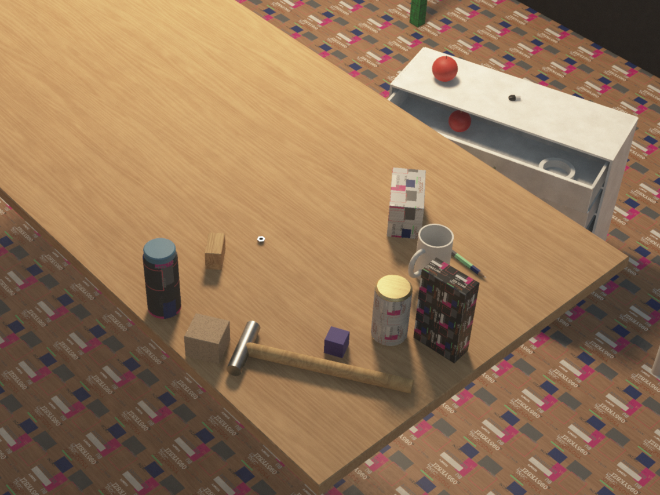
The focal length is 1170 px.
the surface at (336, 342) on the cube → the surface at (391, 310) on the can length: 0.1 meters
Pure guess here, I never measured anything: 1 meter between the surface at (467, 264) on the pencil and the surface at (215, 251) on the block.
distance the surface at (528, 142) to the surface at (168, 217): 1.4 meters
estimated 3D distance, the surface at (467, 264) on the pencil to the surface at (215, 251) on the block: 0.5 meters
